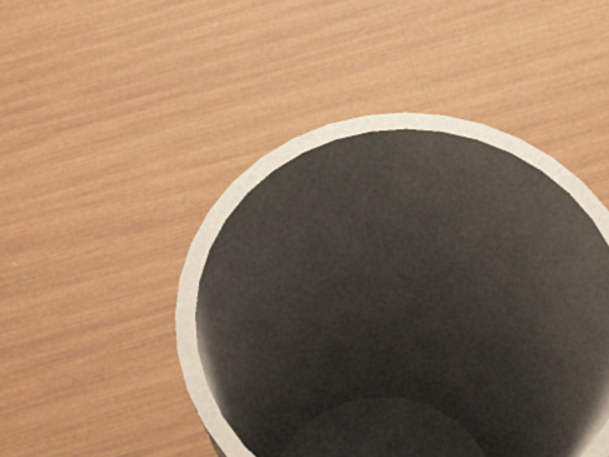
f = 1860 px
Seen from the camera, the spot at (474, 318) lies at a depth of 333 millimeters.
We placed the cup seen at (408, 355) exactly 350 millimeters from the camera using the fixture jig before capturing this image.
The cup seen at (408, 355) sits 350 millimeters from the camera.
